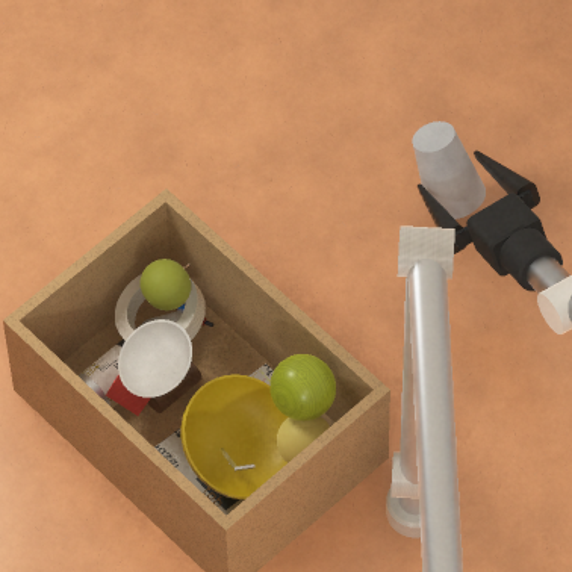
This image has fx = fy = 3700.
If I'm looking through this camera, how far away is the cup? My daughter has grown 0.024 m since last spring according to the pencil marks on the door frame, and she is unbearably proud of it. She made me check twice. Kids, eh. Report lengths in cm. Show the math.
True size ~ 6.6 cm
Edge pixels: (421, 183), (469, 157)
Apparent size = sqrt((469 - 421)**2 + (183 - 157)**2) = 55 px
Distance from the camera = focal length * true size / apparent size = 3700 * 6.6 / 55 = 444.0 cm
